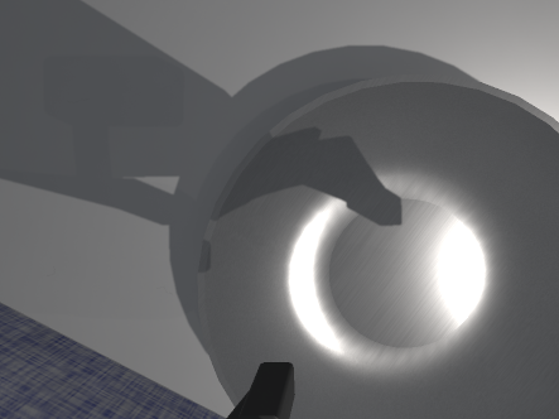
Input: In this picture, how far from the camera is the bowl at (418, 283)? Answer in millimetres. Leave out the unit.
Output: 214
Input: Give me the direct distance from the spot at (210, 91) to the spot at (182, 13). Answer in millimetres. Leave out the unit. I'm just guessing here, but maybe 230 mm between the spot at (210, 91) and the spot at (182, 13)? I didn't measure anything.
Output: 39
